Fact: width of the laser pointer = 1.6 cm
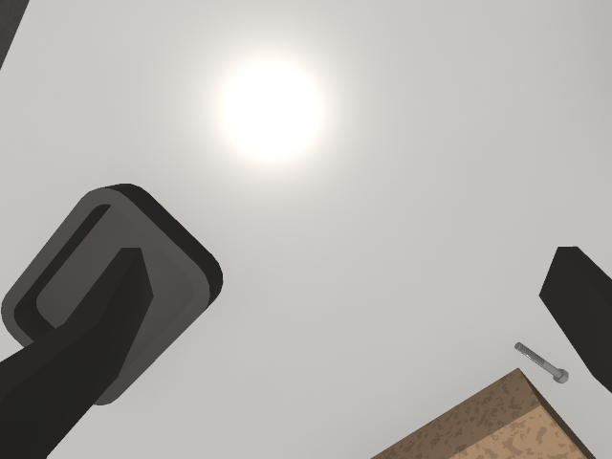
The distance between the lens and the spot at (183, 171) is 21.8 cm.
